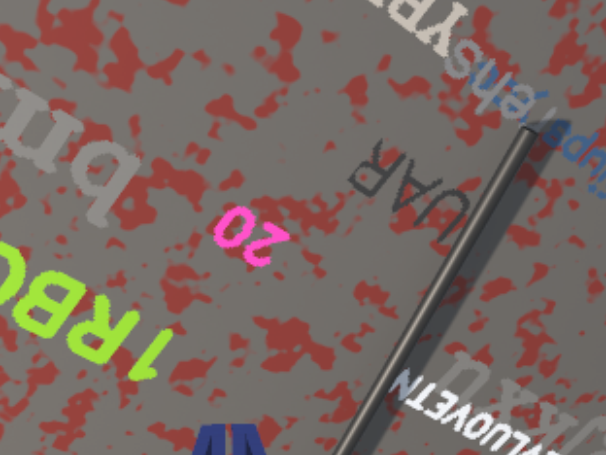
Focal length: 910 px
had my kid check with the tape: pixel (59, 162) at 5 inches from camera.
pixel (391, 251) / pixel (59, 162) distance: 2 inches
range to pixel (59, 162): 5 inches
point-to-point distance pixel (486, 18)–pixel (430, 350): 2 inches
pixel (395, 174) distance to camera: 5 inches
